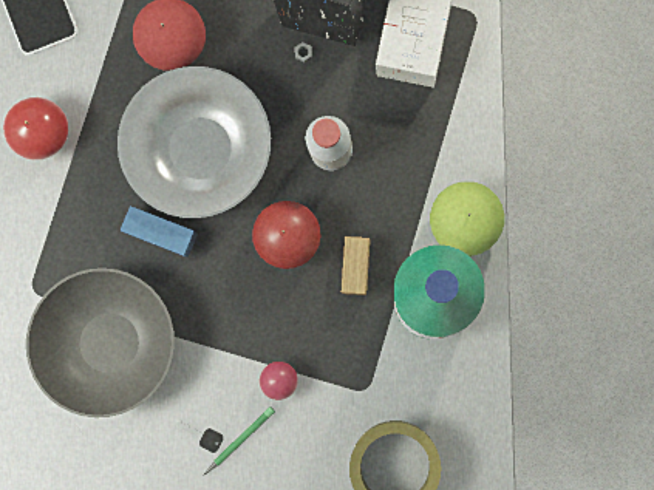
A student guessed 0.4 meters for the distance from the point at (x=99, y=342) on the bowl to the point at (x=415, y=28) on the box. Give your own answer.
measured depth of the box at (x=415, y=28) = 1.5 meters
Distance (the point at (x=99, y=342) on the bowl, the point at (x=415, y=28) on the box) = 0.5 meters
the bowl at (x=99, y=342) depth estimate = 1.5 meters
